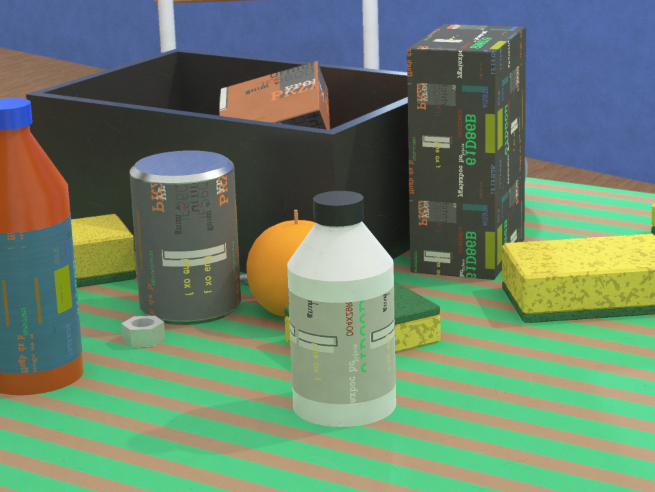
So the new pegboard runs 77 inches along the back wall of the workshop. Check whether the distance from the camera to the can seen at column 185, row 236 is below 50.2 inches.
Yes.
